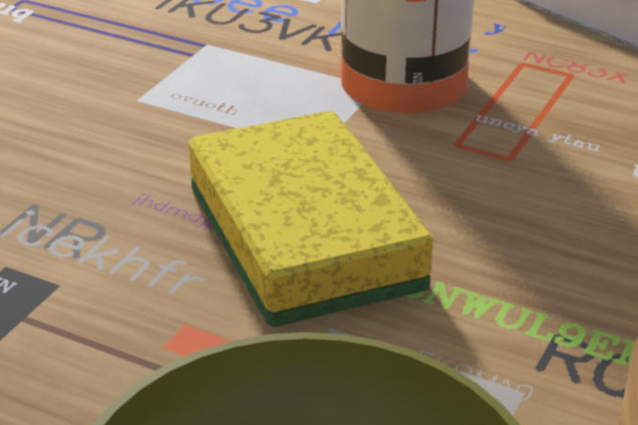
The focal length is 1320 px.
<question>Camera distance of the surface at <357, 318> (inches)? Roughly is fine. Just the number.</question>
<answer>19</answer>
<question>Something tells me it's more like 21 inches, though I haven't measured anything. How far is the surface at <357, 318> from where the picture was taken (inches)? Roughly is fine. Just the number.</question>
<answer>19</answer>
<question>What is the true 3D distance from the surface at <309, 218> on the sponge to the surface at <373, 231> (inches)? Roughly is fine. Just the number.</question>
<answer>1</answer>
